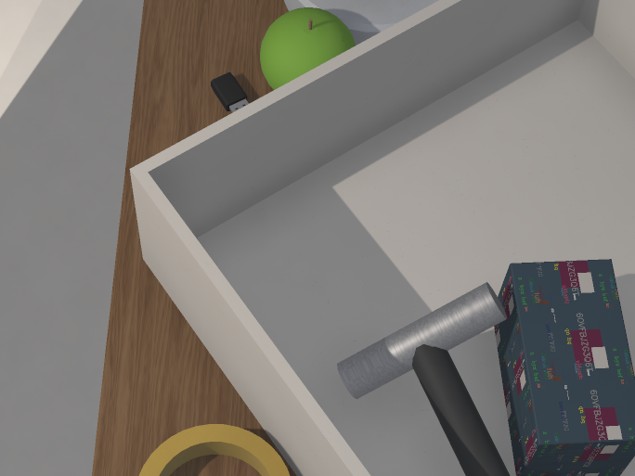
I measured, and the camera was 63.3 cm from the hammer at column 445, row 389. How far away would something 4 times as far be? 253.2 cm
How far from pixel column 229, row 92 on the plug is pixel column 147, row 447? 21.1 cm
